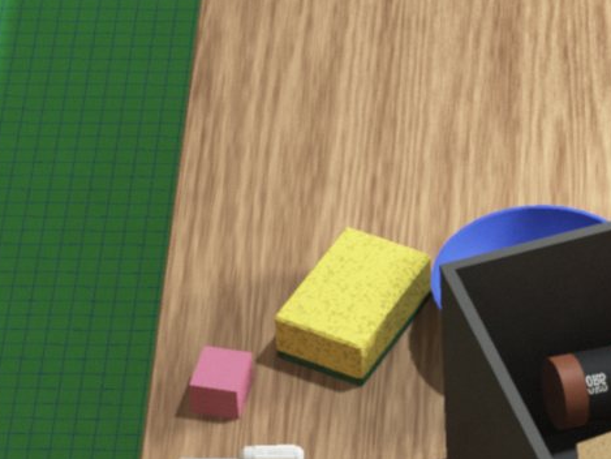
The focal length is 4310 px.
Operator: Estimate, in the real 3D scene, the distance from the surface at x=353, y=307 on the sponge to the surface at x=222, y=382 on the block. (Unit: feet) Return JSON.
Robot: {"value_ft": 0.3}
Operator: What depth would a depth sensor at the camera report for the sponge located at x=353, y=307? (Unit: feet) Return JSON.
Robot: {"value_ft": 9.3}
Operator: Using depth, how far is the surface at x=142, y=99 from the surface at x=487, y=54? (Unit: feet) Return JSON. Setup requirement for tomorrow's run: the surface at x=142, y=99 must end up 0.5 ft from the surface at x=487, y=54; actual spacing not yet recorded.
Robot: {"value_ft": 3.2}
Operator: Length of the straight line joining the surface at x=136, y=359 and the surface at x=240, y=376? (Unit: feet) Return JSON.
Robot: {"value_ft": 3.1}
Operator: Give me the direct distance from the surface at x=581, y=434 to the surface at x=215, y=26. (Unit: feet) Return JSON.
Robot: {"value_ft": 1.6}
